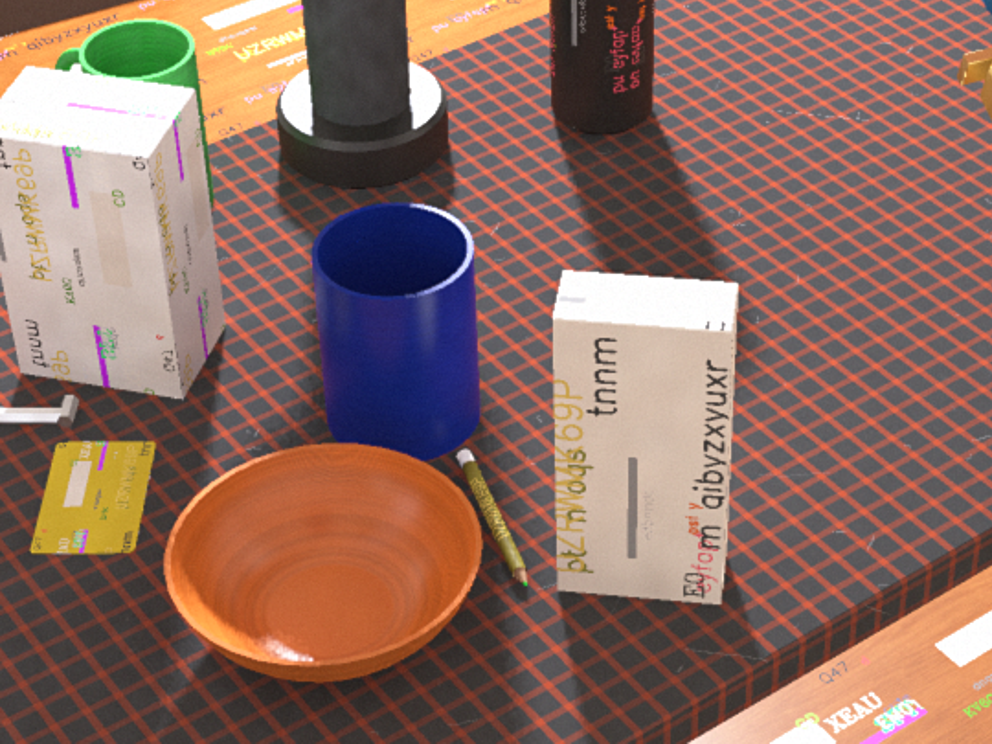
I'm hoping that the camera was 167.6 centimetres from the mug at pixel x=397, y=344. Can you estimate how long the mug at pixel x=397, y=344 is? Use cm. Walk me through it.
Depth ≈ 126.2 cm
Edge pixels: (389, 202), (402, 452)
Span in pixels = √((402 - 389)² + (452 - 202)²) = 250 px
Focal length ≈ 2350 px
True span = depth × span in pixels / focal length = 126.2 × 250 / 2350 = 13.4 cm
